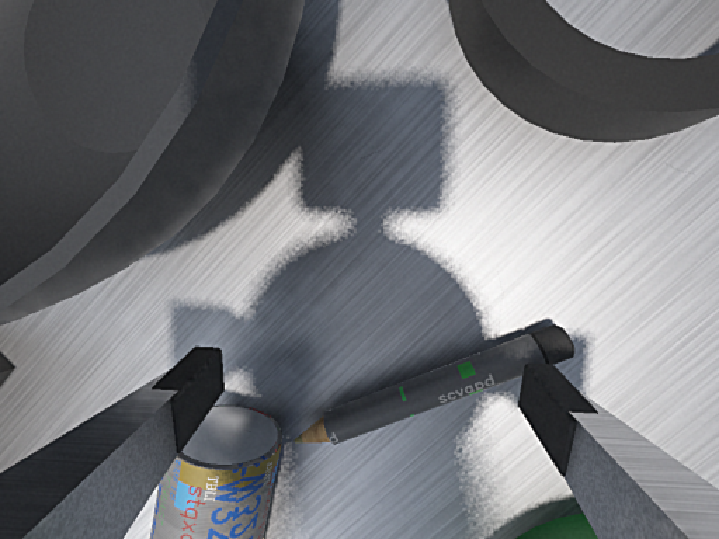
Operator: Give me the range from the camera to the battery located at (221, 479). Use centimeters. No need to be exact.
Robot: Roughly 9 cm
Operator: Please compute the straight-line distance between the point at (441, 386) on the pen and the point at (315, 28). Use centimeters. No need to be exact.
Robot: Roughly 12 cm
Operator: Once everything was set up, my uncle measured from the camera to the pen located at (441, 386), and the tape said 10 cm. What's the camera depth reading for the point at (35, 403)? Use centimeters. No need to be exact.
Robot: Roughly 13 cm
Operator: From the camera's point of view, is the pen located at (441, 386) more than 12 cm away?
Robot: No
